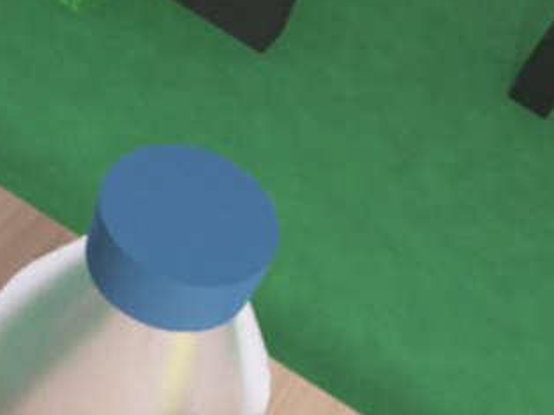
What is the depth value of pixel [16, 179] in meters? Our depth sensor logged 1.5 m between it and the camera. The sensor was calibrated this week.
1.5 m

